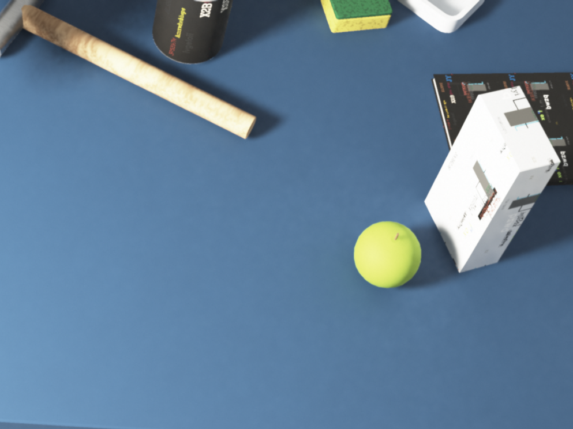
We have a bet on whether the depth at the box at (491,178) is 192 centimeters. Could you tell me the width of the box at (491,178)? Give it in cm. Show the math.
Depth ≈ 136.2 cm
Endpoints: (449, 153), (532, 206)
Apparent size = √((532 - 449)² + (206 - 153)²) = 98 px
Focal length ≈ 1430 px
Physical size = depth · apparent size / focal length = 136.2 · 98 / 1430 = 9.3 cm
